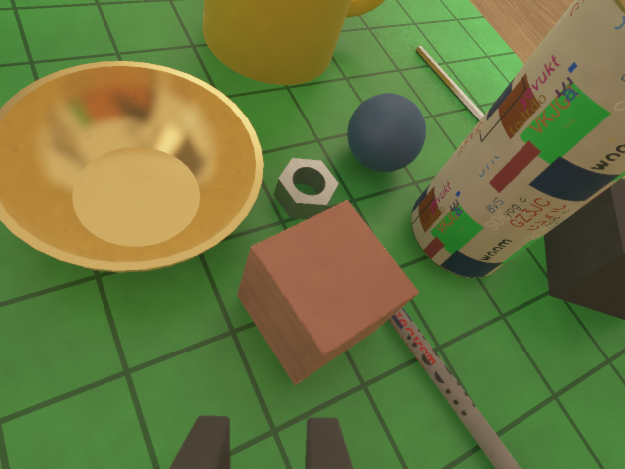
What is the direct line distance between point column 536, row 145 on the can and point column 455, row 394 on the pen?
Estimated: 10.2 cm.

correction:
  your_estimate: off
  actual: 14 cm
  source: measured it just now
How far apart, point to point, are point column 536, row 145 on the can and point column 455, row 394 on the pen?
No need to estimate: it's 14 cm.

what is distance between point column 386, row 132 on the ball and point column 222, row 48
I get 14.7 cm.

